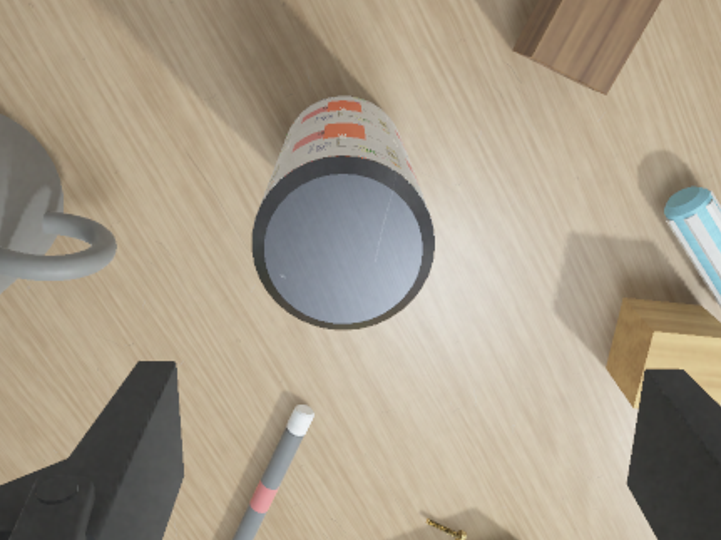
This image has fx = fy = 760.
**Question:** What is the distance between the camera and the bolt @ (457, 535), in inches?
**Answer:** Looks like 16.1 inches.

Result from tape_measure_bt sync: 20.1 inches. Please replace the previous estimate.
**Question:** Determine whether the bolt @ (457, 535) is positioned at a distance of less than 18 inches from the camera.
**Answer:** No.

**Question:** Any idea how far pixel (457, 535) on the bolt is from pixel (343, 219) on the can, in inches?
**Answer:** 12.6 inches

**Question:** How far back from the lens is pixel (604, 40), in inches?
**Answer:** Depth: 14.4 inches.

